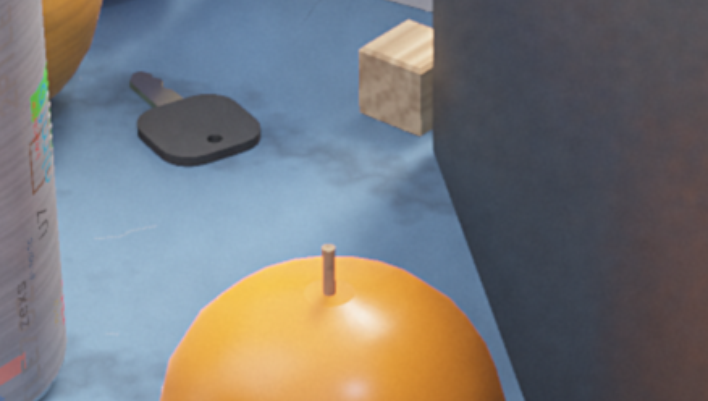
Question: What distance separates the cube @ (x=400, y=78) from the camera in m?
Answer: 0.734

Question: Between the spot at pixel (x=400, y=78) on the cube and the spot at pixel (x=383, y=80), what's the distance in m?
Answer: 0.006

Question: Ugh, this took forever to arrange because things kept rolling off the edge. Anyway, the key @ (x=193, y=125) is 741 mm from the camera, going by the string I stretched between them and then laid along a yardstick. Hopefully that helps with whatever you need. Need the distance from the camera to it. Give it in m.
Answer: 0.741

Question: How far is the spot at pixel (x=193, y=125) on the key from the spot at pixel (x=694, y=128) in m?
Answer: 0.281

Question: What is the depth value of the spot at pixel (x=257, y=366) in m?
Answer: 0.558

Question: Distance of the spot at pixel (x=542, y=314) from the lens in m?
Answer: 0.616

